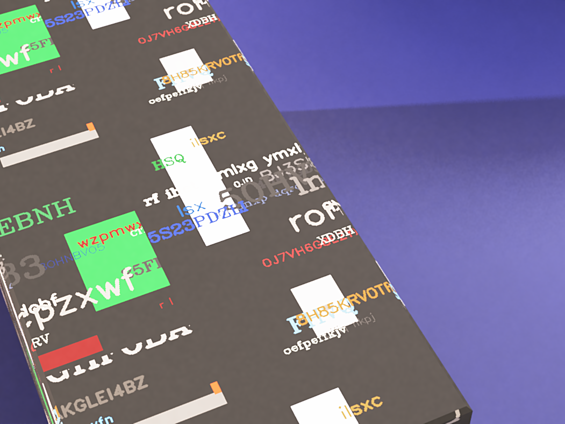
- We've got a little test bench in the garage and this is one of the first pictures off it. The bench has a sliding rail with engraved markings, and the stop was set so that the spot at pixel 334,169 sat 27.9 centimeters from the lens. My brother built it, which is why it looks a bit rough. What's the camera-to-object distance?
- 27.9 centimeters
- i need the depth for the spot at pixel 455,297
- 25.3 centimeters
